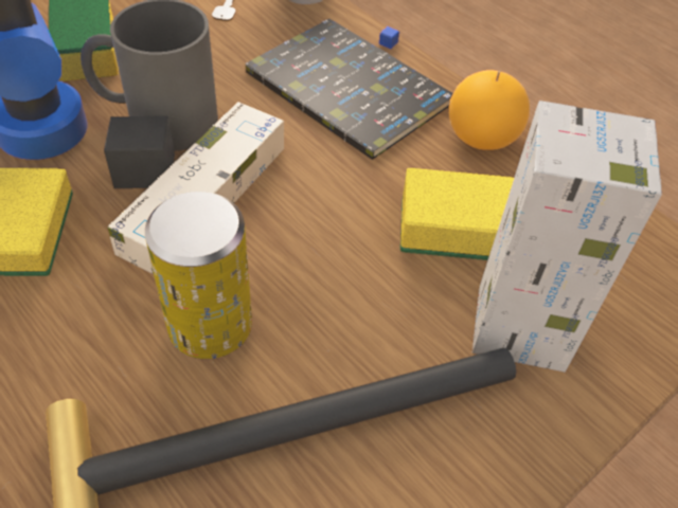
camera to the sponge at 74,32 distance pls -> It's roughly 761 millimeters from the lens.
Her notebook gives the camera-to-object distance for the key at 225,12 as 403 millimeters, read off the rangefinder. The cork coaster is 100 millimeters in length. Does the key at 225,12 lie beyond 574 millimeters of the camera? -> No
